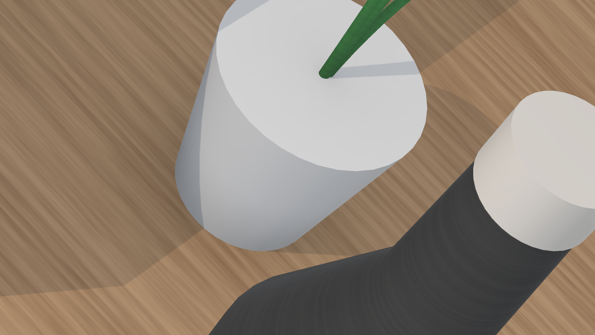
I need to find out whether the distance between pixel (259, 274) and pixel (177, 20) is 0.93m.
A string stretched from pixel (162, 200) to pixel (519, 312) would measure 0.16m.
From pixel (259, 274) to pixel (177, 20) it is 0.12m.
